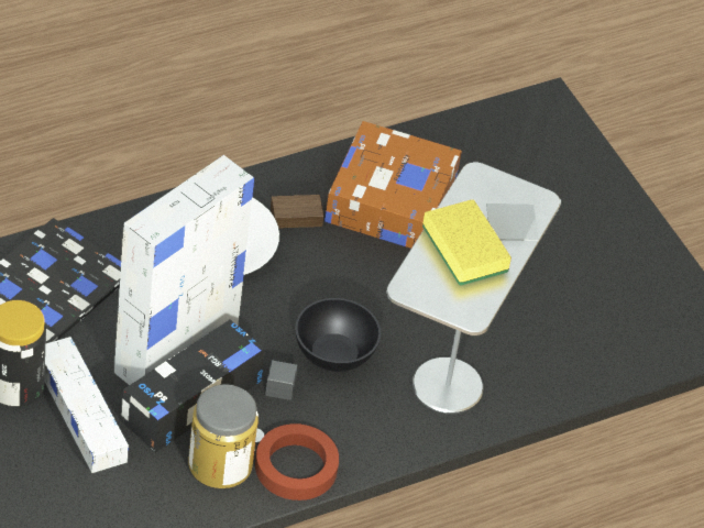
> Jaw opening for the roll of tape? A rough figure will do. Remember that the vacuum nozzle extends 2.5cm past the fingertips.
Around 11cm
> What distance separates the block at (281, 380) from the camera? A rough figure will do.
Around 397cm
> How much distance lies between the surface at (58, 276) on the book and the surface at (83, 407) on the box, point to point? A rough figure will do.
Around 26cm
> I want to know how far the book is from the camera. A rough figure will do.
Around 409cm
